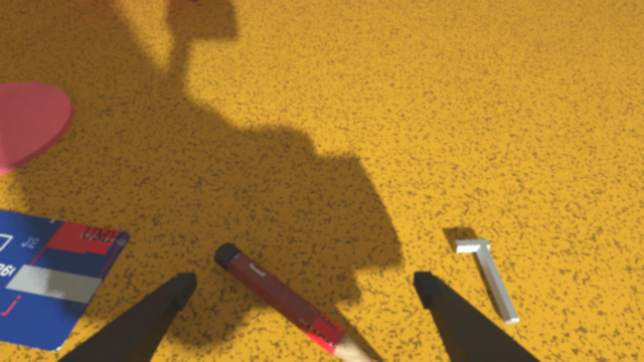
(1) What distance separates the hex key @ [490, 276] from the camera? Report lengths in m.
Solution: Close to 0.15m.
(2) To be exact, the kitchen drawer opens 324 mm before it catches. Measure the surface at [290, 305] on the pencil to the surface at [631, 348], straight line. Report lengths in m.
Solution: About 0.143m, straight-line.
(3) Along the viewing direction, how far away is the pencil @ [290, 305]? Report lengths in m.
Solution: About 0.132m.
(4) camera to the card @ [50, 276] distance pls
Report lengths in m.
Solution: Maybe 0.145m.
